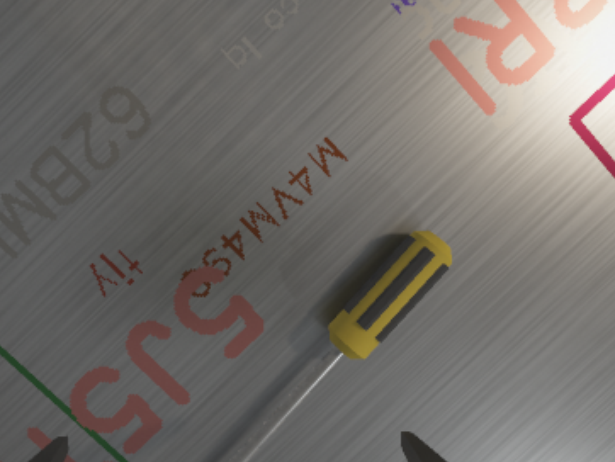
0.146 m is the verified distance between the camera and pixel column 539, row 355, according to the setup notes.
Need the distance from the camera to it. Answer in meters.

0.146

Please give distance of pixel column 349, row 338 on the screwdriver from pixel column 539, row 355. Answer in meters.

0.051

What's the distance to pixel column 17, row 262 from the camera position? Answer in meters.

0.122

